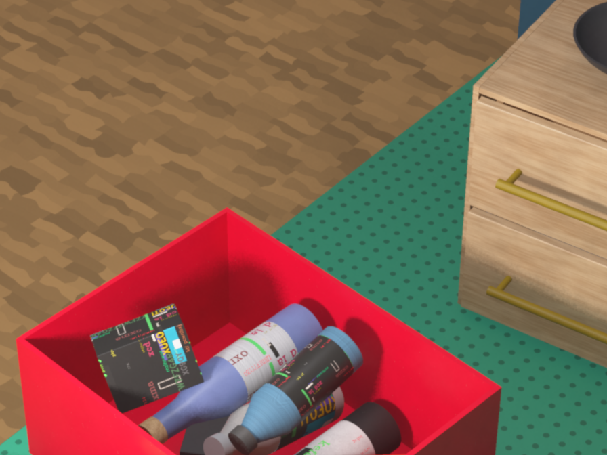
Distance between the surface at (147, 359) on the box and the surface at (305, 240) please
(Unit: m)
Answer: roughly 0.46 m
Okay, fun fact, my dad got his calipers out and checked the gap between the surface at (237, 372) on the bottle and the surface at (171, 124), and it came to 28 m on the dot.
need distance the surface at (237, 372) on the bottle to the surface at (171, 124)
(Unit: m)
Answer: 28 m can't be right. It looks like about 1.59 m.
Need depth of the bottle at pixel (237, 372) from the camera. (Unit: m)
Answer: roughly 2.11 m
